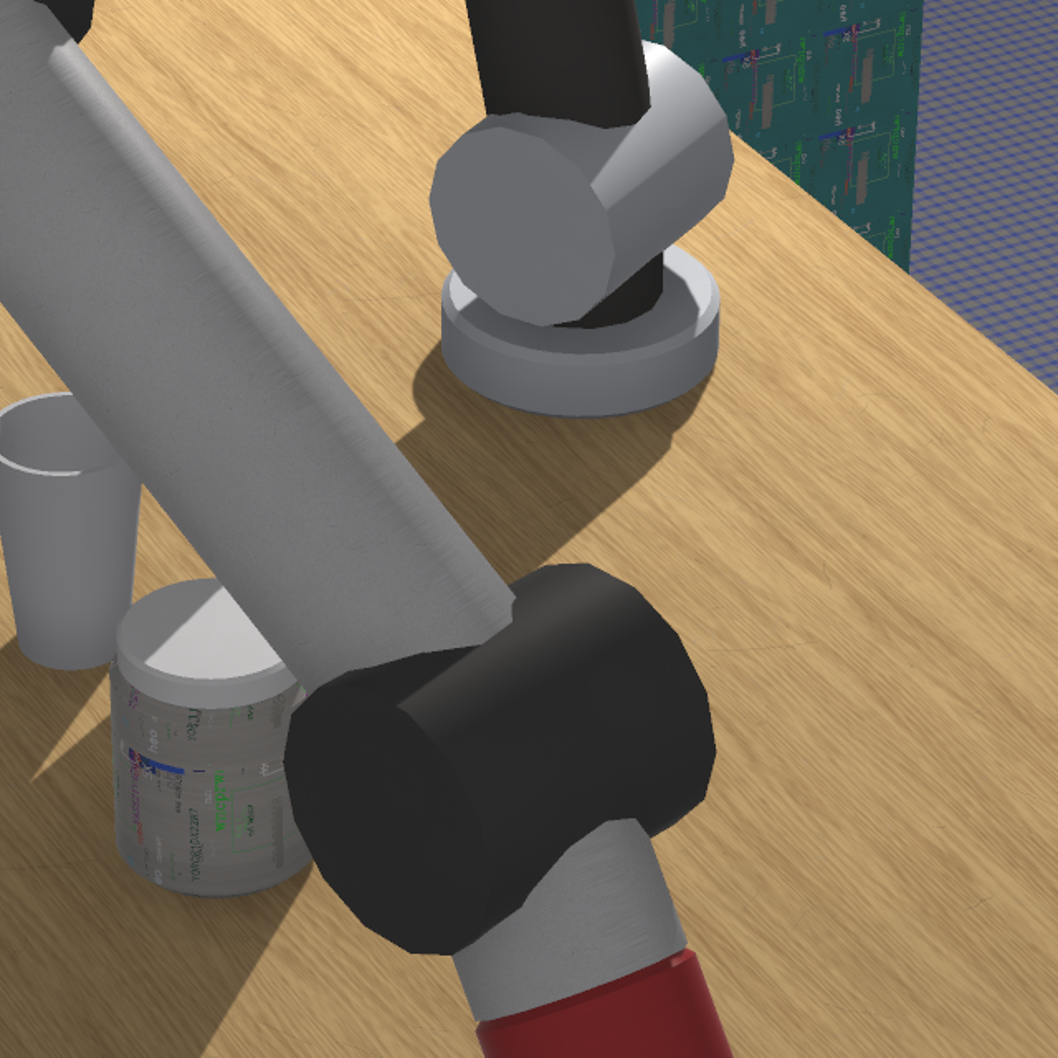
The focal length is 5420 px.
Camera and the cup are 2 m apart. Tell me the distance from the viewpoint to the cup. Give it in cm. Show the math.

Distance from the camera = 200.0 cm (your figure)
Answer: 200.0 cm
